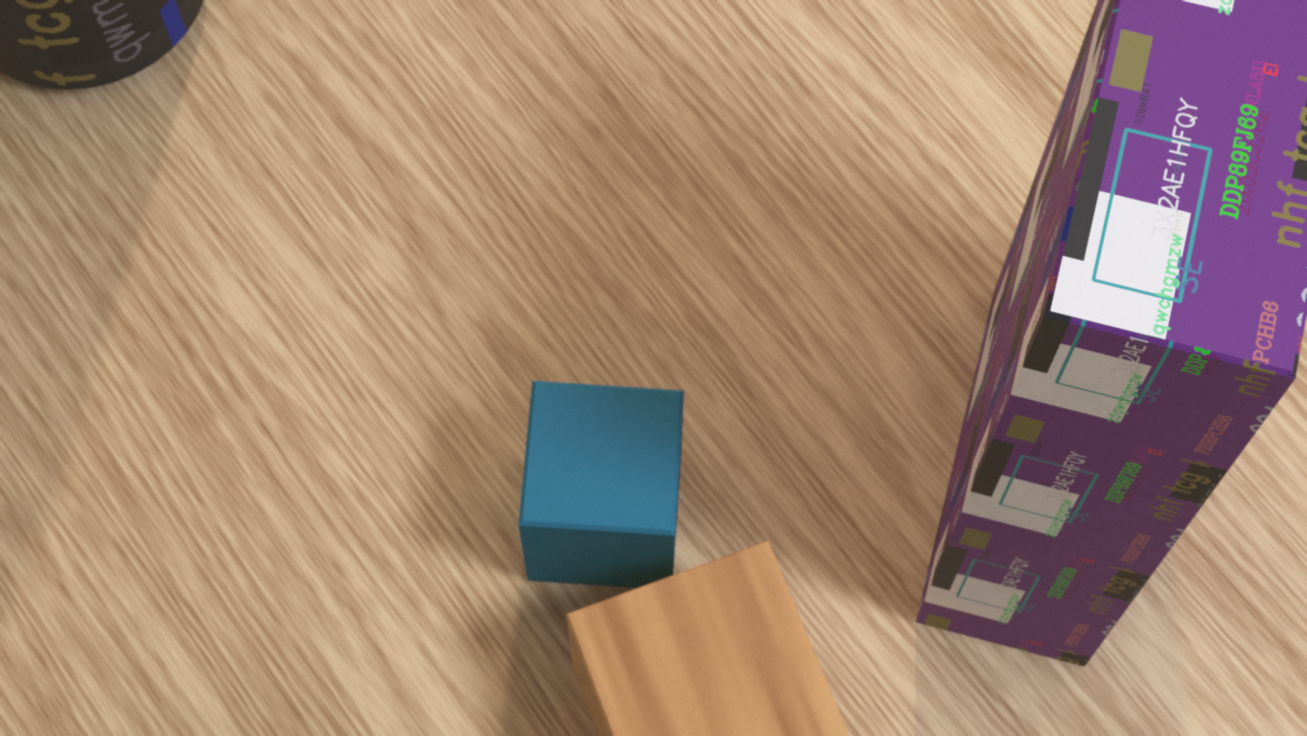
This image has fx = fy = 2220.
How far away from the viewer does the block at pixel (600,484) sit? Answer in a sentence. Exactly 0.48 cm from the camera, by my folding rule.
0.48 cm can't be right. It looks like about 0.482 meters.
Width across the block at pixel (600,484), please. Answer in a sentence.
It measures about 0.034 meters.
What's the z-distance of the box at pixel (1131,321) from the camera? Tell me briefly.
0.348 meters, roughly.
